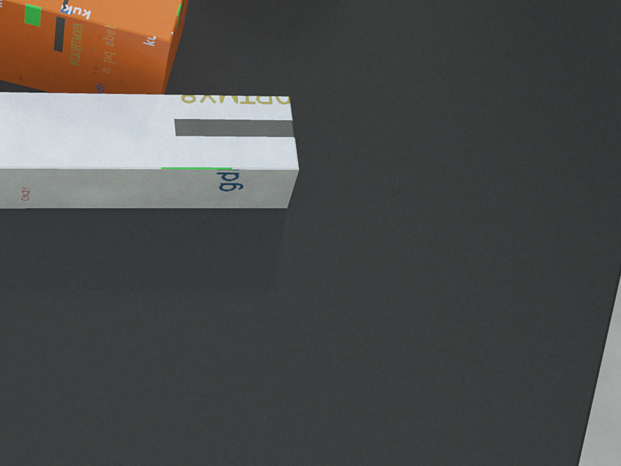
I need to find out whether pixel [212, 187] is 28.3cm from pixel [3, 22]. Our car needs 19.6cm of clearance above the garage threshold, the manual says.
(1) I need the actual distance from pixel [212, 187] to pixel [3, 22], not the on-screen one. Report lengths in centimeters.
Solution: About 13.7cm, straight-line.
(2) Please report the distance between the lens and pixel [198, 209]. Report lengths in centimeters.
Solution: Maybe 87.3cm.
